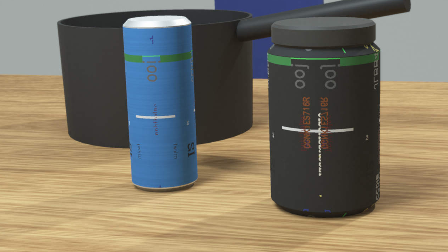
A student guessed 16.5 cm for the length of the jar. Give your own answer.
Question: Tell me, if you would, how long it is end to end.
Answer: 14.3 cm

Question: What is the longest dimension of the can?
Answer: 13.6 cm

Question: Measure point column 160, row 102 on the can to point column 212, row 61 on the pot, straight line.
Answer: 16.9 cm

